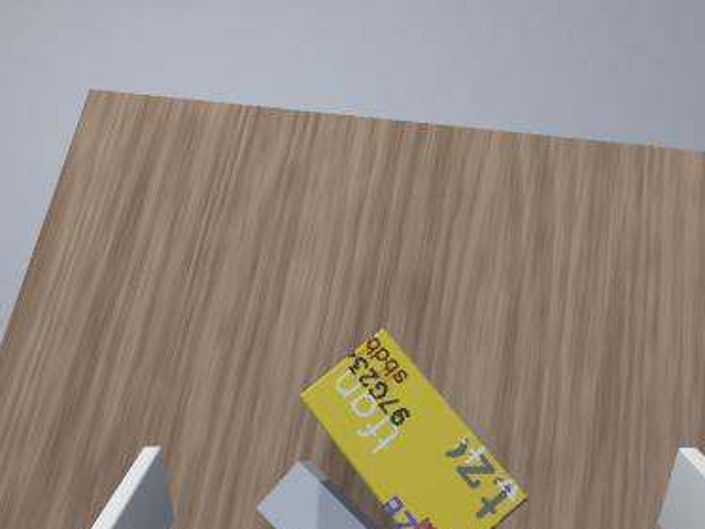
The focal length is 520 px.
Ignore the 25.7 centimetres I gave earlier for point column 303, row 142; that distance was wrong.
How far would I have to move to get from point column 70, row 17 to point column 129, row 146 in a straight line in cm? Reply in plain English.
147.9 cm

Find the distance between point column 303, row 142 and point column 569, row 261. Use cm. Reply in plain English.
Roughly 16.5 cm in a straight line.

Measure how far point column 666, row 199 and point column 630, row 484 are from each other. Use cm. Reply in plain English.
roughly 14.9 cm

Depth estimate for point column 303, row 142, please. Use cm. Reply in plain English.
31.7 cm from the camera.

